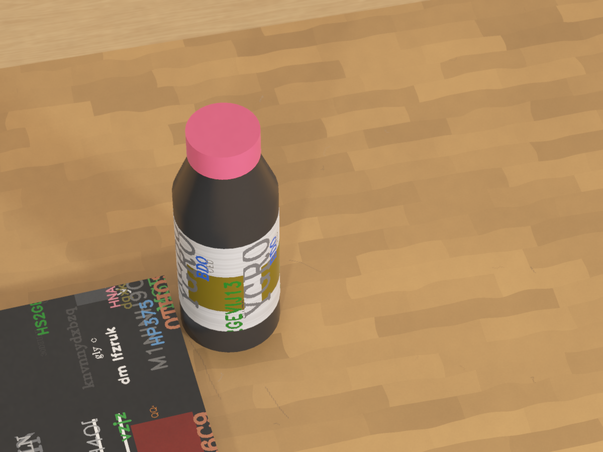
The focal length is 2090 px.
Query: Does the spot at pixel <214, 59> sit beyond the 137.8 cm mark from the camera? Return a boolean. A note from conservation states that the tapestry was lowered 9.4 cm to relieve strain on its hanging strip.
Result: false
